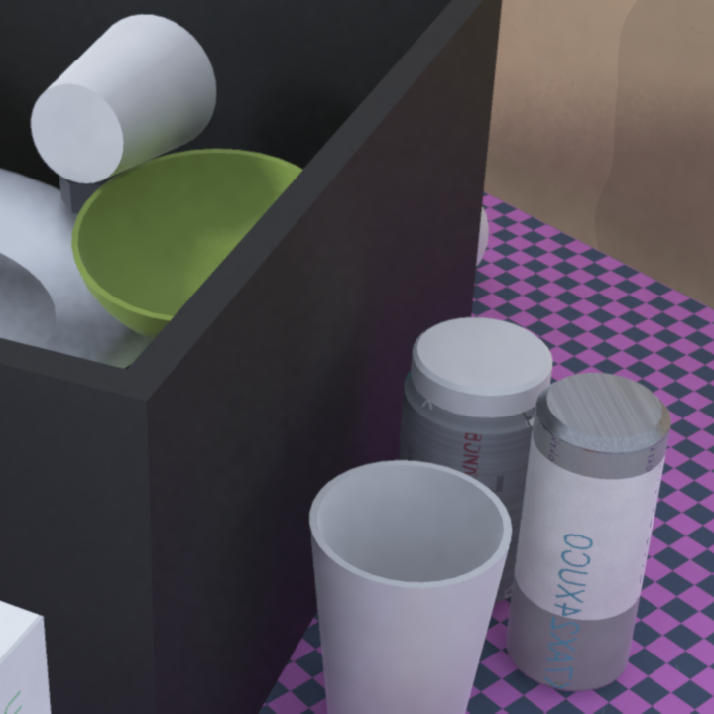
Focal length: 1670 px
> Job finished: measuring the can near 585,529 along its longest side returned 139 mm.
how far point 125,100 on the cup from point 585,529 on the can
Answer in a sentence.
A string stretched from point 125,100 on the cup to point 585,529 on the can would measure 289 mm.
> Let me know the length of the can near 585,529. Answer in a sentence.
Along its longest axis, the can near 585,529 measures 139 mm.
